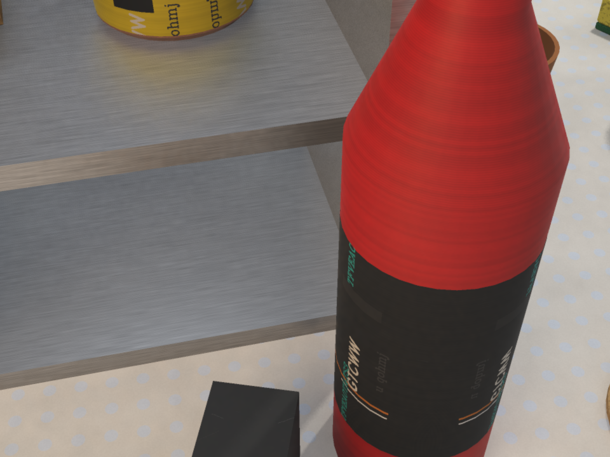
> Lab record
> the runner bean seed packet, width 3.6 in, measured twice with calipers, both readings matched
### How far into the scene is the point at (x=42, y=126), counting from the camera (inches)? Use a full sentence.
The camera is separated from the point at (x=42, y=126) by 13.5 in.

